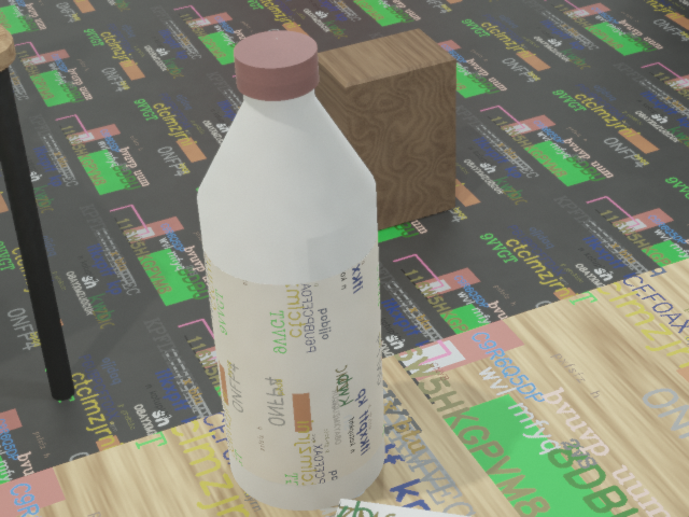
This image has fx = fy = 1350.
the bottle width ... 6.6 cm
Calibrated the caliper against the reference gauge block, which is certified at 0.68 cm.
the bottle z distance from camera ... 50.1 cm
